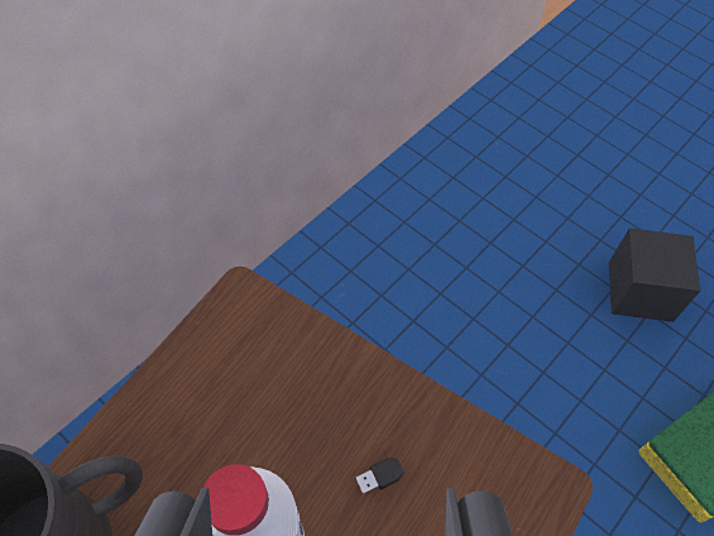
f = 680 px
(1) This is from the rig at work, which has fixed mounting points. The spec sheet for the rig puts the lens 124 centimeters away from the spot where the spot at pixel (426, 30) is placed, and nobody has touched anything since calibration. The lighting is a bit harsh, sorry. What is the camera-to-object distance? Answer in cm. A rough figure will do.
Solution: 124 centimeters.
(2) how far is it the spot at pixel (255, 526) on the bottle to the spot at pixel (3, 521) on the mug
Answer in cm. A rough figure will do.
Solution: About 25 centimeters.
